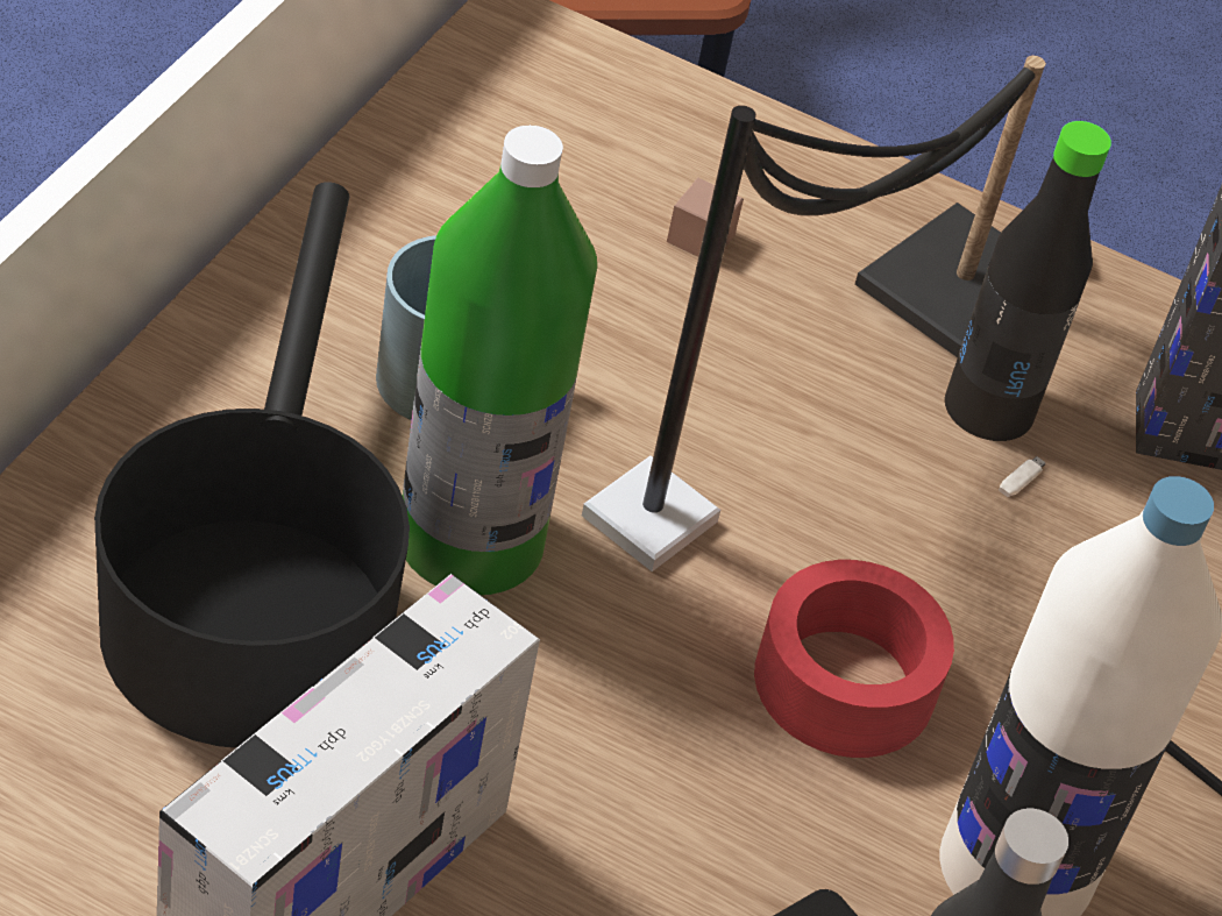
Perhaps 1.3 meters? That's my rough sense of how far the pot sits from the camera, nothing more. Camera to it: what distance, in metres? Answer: roughly 1.55 meters
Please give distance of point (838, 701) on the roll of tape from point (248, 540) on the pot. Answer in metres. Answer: roughly 0.36 meters
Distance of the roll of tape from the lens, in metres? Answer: roughly 1.48 meters
